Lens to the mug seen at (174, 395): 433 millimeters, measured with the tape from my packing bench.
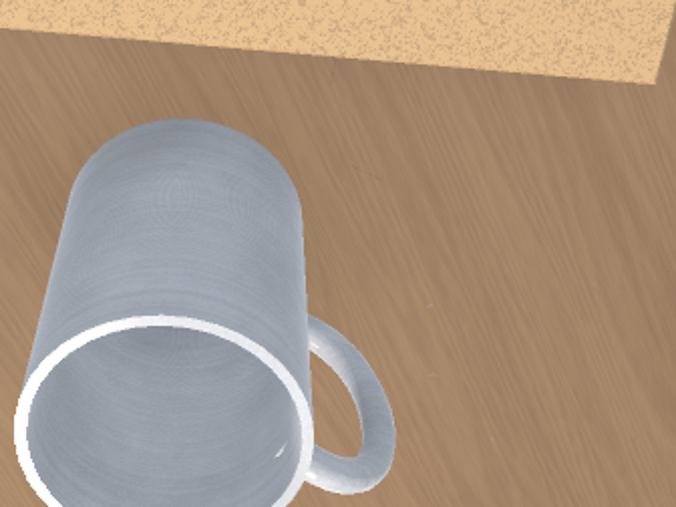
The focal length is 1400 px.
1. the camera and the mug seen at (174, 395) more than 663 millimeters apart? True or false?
False
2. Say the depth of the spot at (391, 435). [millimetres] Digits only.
415
